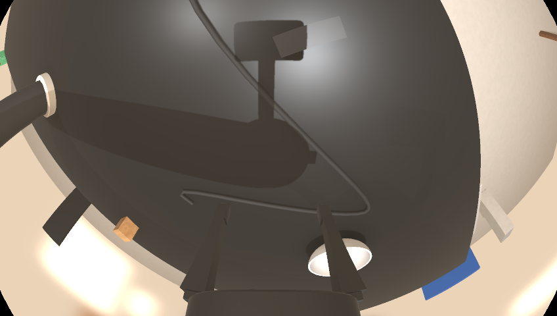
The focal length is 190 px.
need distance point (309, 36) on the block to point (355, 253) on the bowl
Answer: 33.9 cm
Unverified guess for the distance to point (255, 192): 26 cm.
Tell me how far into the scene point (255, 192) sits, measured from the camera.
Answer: 24.1 cm
